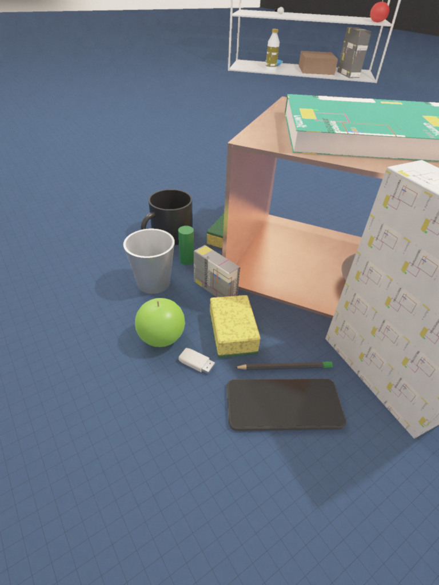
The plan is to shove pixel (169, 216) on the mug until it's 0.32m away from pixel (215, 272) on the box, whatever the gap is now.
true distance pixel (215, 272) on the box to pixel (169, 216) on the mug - 0.18m
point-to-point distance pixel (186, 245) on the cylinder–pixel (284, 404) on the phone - 0.34m
